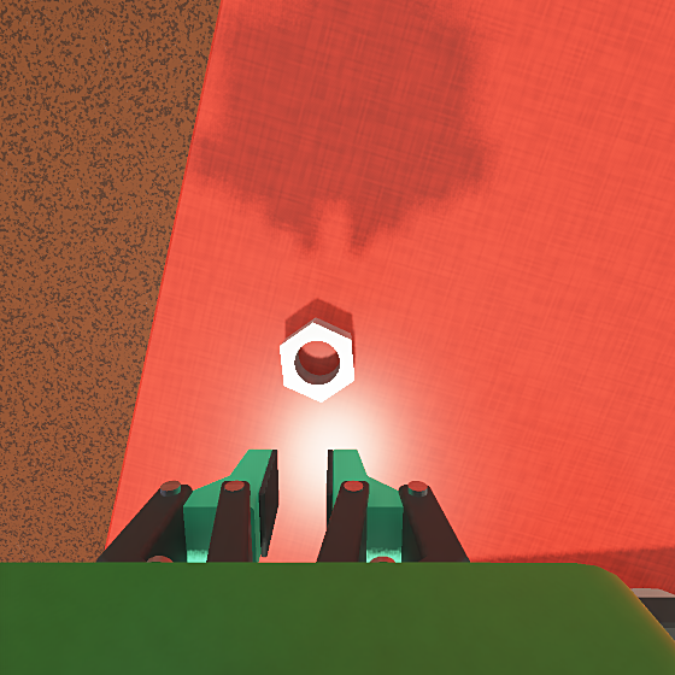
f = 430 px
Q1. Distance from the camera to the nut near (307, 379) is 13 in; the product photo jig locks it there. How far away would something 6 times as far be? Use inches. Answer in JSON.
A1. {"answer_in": 78}

